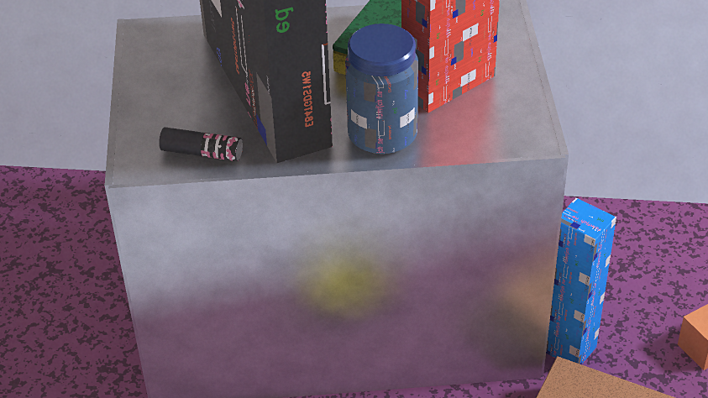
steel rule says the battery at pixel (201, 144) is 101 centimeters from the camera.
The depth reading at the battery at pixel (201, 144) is 101 centimeters.
